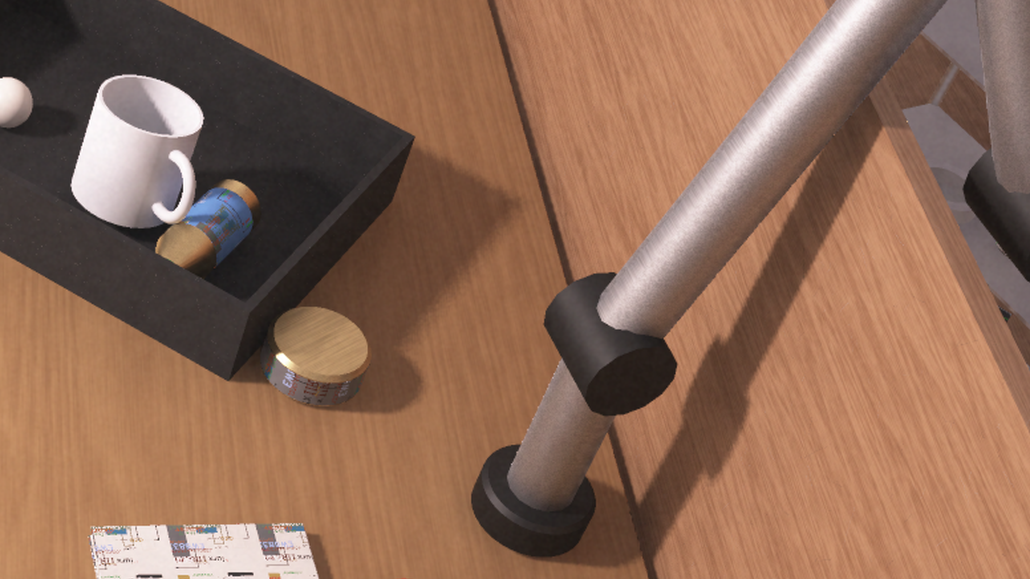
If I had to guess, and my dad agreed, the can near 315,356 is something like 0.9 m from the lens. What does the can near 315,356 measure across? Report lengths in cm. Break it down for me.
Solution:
Depth ≈ 157.2 cm
Endpoints: (266, 340), (365, 373)
Size in the image = √((365 - 266)² + (373 - 340)²) = 104 px
Focal length ≈ 2000 px
True size = depth · size in the image / focal length = 157.2 · 104 / 2000 = 8.2 cm
